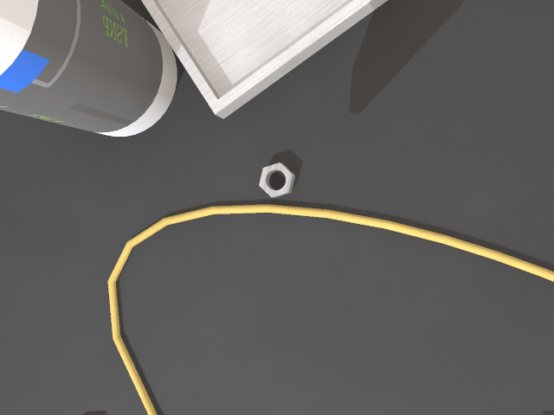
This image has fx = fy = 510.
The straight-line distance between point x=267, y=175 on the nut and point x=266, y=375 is 3.4 inches.
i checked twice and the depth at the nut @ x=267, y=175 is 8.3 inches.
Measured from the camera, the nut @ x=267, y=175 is 8.3 inches away.
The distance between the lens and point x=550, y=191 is 7.6 inches.
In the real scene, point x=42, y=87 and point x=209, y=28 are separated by 3.4 inches, point to point.
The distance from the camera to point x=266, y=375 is 8.6 inches.
